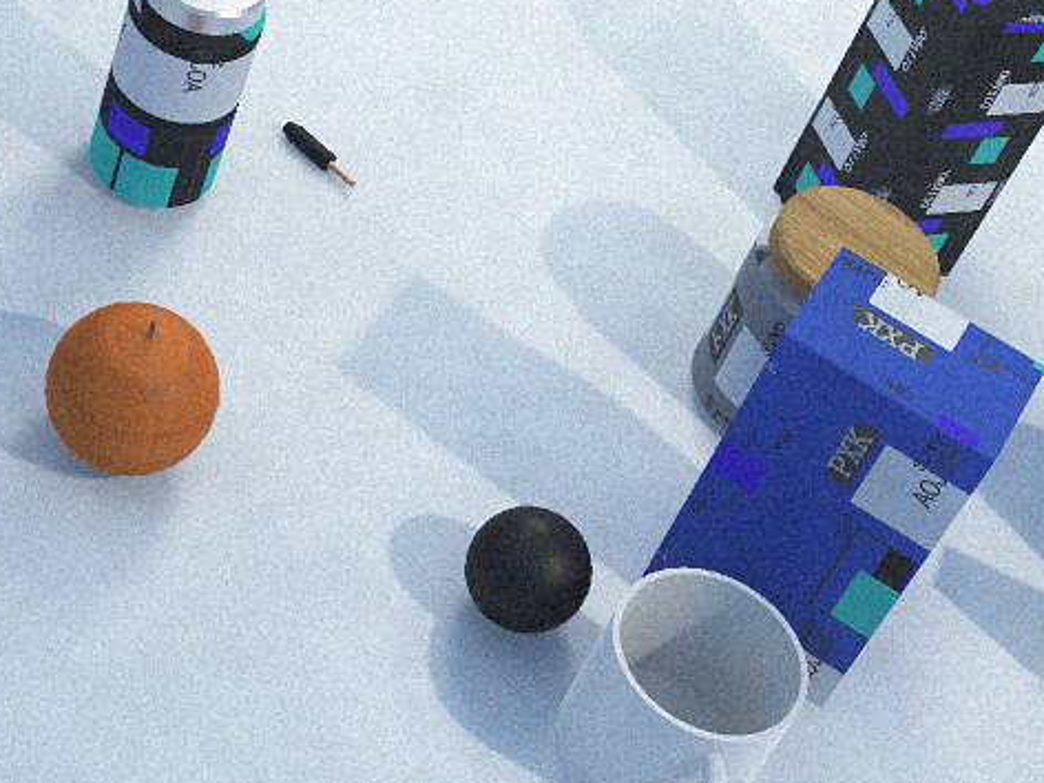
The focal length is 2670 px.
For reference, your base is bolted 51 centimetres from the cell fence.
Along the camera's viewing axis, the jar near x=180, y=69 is 125.6 centimetres out.
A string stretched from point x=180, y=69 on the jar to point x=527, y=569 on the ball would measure 28.6 centimetres.
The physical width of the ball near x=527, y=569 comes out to 5.5 centimetres.
